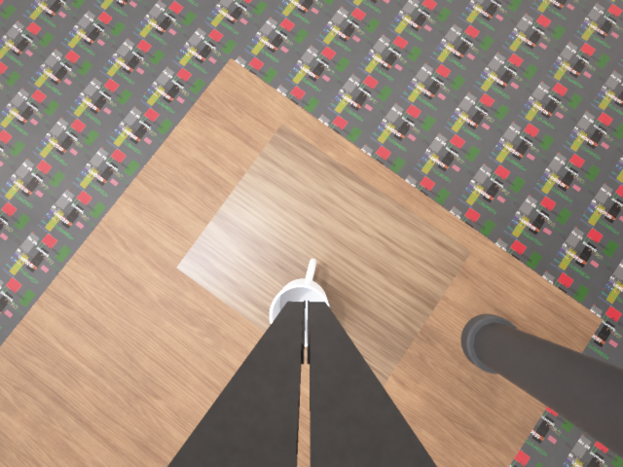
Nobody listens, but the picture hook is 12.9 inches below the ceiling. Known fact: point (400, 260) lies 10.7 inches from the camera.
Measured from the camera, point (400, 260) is 10.7 inches away.
